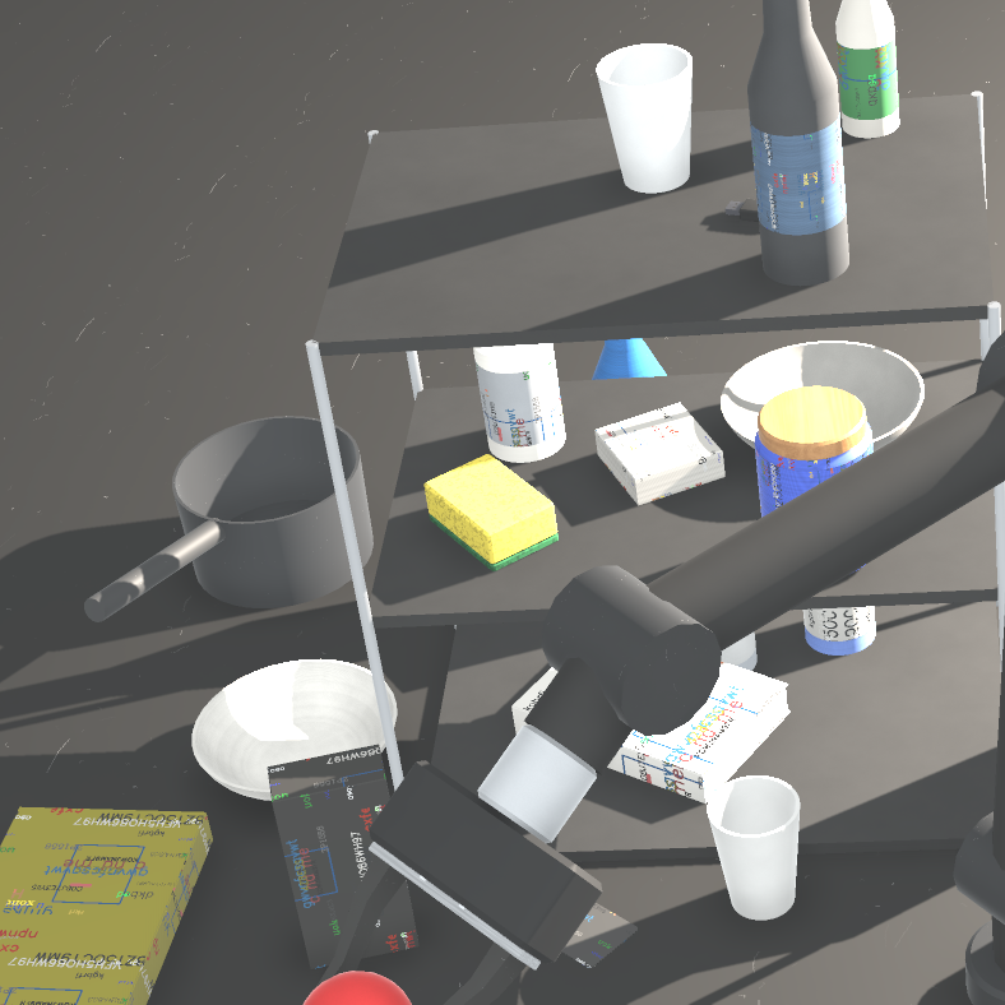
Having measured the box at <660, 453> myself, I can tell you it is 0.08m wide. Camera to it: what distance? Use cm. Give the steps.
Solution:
Real size ≈ 8.0 cm (your figure)
Endpoints: (610, 470), (709, 436)
Apparent size = √((709 − 610)² + (470 − 436)²) = 105 px
Focal length ≈ 2810 px
Depth = focal length × real size ÷ apparent size = 2810 × 8.0 ÷ 105 = 214.1 cm
